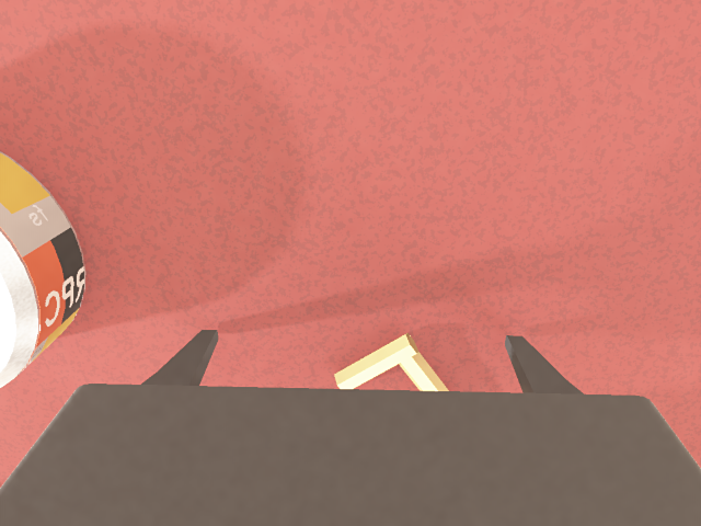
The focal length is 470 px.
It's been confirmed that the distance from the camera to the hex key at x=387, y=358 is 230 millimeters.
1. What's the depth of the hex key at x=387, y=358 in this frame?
230 millimeters
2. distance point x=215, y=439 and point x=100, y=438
32 millimeters
